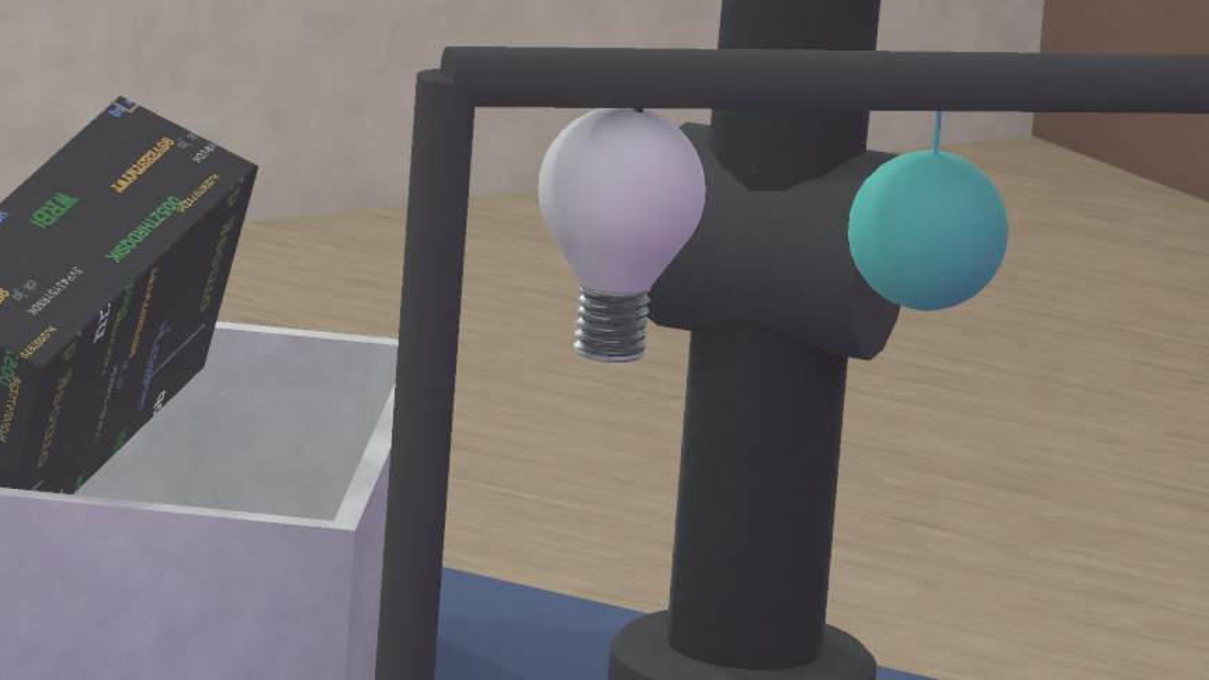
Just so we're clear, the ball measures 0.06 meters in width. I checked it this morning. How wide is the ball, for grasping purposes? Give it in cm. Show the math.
Actual size = 6.0 cm (your figure)
So the width is 6.0 cm.
